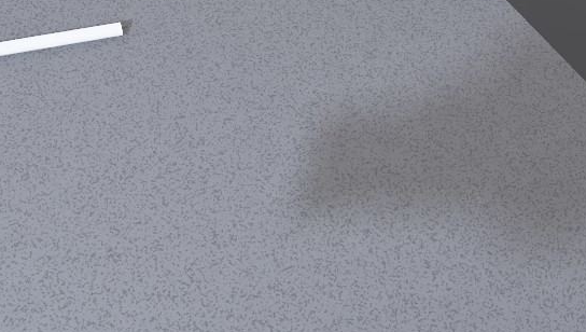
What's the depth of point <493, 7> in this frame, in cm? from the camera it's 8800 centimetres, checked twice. It looks closer to 32.7 centimetres, so I'd double-check that 8800 centimetres.
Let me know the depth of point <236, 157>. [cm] Roughly 25.5 centimetres
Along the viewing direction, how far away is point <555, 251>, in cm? Roughly 25.5 centimetres
